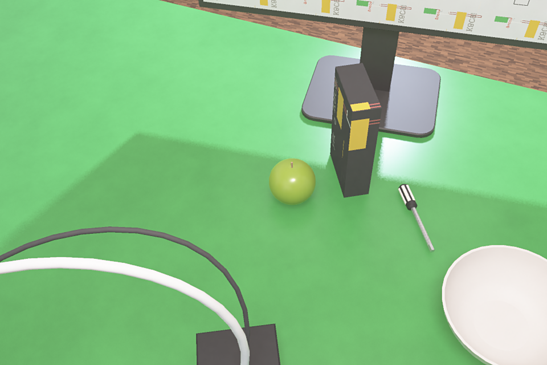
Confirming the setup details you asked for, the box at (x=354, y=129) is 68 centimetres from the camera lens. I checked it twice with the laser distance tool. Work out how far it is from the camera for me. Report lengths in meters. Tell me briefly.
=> The range from the camera to the box at (x=354, y=129) is 0.68 m.
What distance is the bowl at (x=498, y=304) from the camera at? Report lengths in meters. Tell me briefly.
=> The bowl at (x=498, y=304) sits 0.668 m from the camera.
